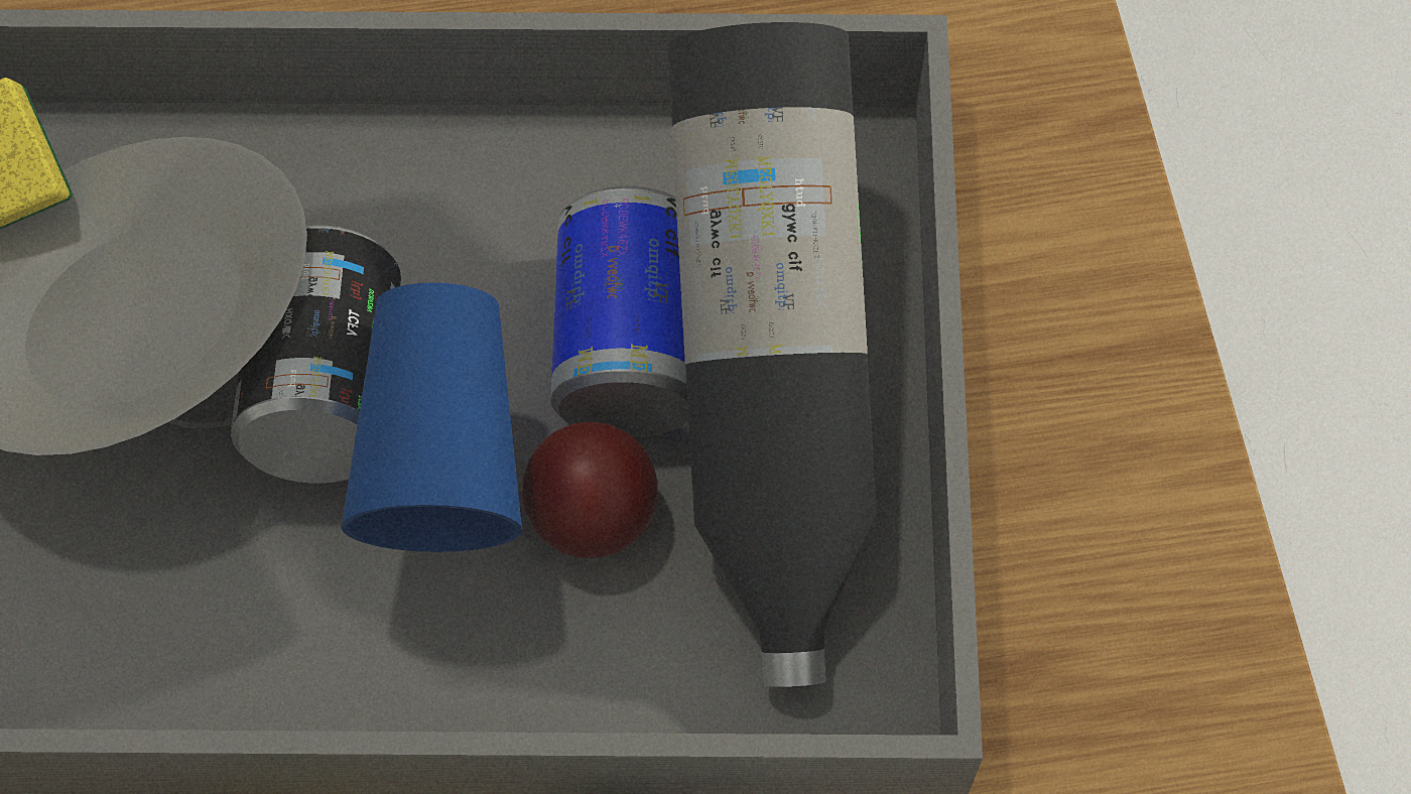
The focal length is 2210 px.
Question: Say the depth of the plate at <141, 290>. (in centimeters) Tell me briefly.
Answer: About 110.8 cm from the camera.

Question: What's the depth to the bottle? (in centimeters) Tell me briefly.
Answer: Roughly 102.3 cm from the viewpoint.

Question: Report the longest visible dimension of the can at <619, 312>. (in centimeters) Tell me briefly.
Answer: 12.1 cm, roughly.

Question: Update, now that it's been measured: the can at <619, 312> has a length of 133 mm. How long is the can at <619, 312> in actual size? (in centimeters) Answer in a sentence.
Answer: It's 13.3 cm long.

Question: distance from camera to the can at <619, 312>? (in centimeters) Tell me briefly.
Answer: 118.2 cm from the camera.

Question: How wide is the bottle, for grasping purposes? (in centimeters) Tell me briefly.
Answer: 9.4 cm

